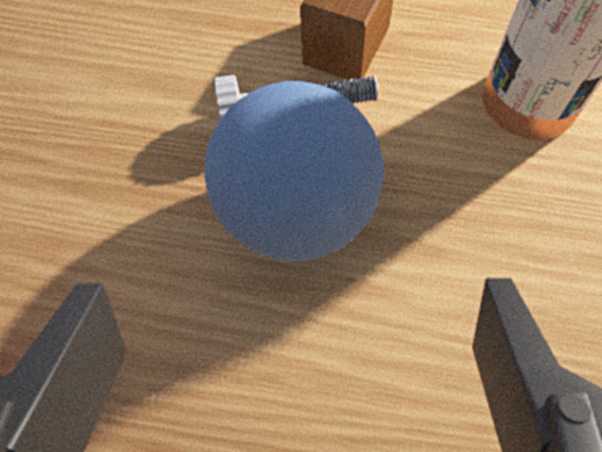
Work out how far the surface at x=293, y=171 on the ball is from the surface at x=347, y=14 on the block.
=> Around 0.1 meters.
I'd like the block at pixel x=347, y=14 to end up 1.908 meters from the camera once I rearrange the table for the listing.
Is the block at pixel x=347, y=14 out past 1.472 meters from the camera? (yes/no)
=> No.
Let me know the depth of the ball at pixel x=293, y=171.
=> Around 0.161 meters.
